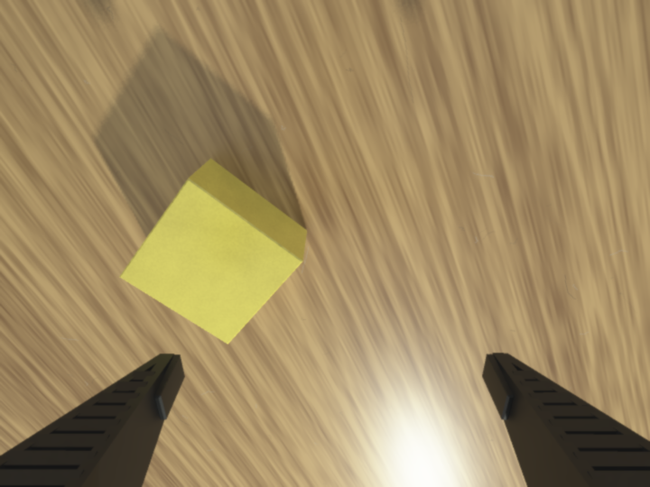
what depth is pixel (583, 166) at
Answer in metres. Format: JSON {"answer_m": 0.159}
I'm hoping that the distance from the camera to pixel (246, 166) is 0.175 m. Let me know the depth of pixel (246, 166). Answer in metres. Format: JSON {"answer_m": 0.16}
